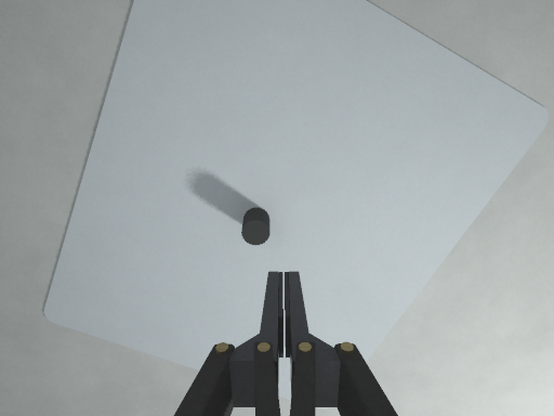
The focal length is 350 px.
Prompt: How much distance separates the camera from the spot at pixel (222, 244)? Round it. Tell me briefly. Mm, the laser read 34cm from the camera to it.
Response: The stated value is 34cm.

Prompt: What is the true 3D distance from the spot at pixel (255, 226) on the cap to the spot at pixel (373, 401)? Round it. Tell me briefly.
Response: Straight line: 19cm.

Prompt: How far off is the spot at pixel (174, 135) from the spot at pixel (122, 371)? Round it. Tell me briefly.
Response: It comes to 28cm.

